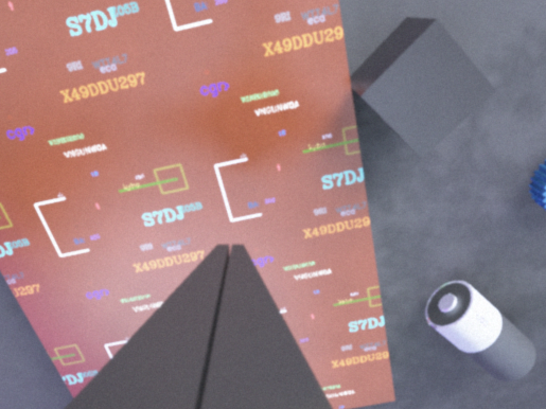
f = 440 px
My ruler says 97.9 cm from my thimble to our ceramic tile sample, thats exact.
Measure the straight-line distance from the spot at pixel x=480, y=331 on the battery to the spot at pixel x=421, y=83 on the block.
11.7 cm

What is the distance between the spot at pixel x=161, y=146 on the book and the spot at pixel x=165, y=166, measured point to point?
0.8 cm

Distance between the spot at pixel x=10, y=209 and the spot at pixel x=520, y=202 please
21.9 cm

